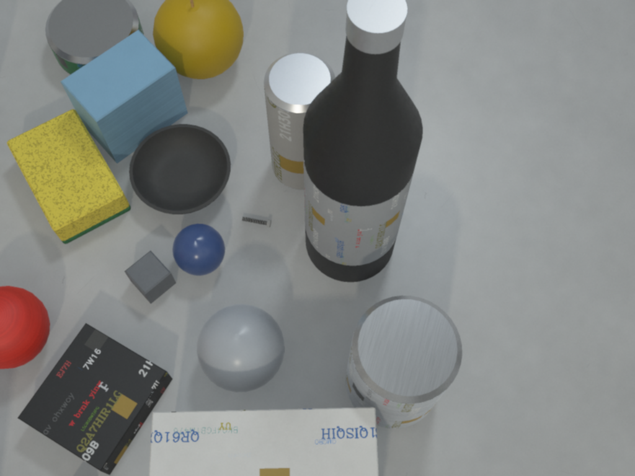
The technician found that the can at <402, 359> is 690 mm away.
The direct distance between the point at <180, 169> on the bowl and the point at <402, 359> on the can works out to 386 mm.
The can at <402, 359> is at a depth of 690 mm.
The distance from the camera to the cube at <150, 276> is 838 mm.
